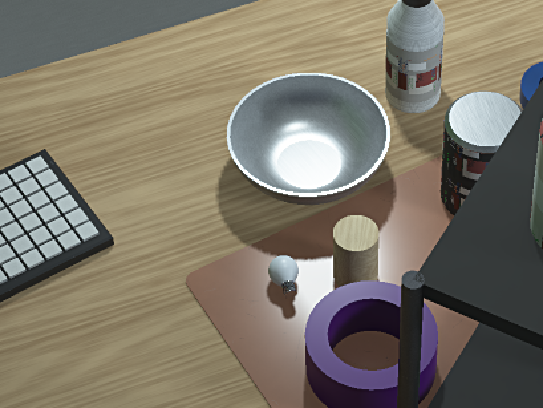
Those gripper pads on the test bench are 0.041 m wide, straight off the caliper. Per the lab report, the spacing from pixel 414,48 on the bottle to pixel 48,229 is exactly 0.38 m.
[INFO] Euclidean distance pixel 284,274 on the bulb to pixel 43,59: 1.58 m
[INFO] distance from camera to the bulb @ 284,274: 1.86 m
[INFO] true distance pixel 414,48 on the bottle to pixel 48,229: 0.38 m
